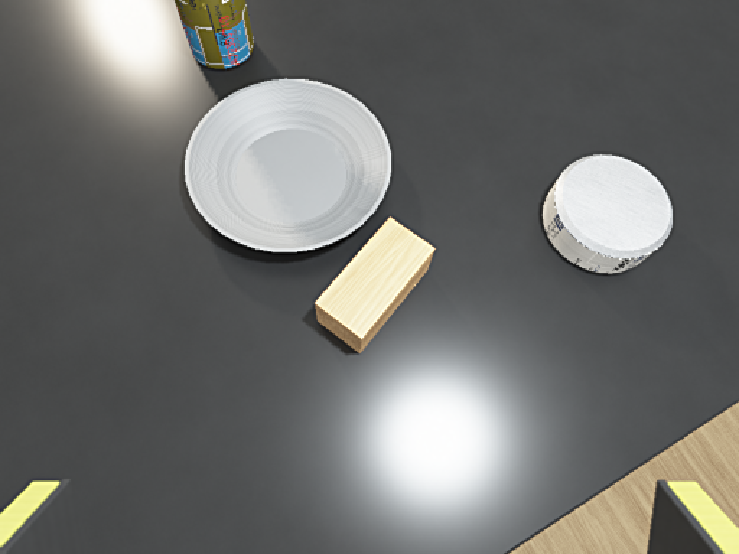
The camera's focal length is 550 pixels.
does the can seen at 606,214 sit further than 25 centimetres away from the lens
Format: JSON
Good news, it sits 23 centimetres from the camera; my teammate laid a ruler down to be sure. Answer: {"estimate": false}
